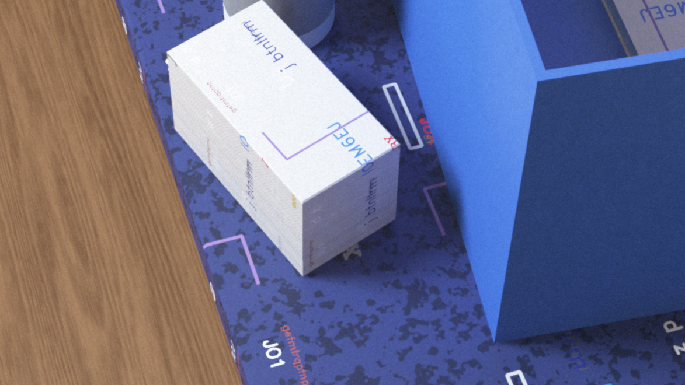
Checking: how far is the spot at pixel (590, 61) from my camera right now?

1061 mm

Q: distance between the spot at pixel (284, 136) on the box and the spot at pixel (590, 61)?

216 mm

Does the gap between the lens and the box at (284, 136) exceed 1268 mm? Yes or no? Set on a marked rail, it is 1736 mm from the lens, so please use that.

yes

